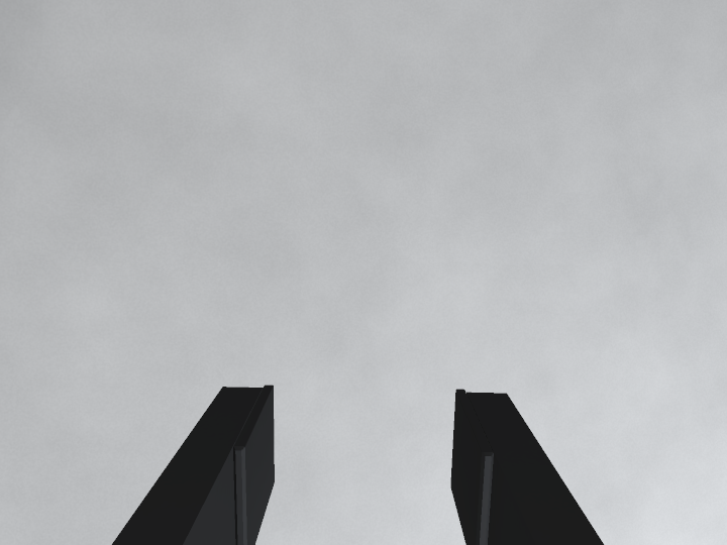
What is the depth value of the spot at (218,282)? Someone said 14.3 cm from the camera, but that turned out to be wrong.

~17.7 cm

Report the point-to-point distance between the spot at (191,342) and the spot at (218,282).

~2.2 cm

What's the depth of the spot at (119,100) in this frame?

~16.7 cm

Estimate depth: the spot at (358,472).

~19.1 cm

